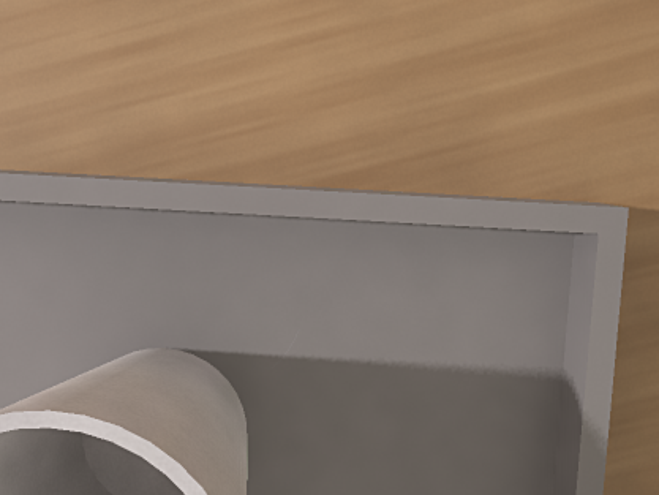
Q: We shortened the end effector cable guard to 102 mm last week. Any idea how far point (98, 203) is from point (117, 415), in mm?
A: 71 mm
